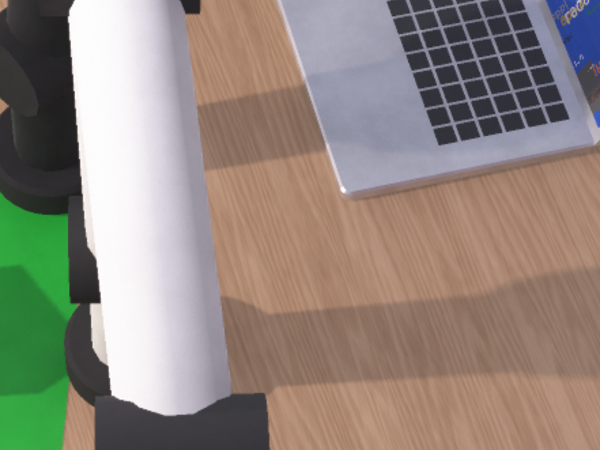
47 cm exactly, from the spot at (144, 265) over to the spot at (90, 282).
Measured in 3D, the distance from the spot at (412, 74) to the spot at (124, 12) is 75 cm.
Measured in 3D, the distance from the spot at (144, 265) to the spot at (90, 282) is 47 cm.
